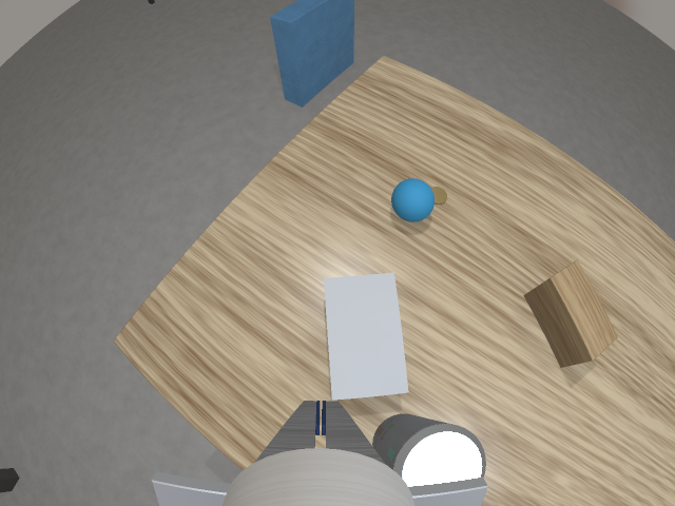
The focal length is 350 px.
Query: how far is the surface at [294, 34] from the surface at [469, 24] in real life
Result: Approx. 143.3 centimetres.
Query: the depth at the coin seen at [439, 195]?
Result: Approx. 37.5 centimetres.
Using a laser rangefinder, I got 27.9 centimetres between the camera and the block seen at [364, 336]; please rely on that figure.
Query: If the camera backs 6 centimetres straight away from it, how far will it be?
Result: 33.9 centimetres.
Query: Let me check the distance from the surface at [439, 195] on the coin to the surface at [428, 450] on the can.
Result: Approx. 27.7 centimetres.
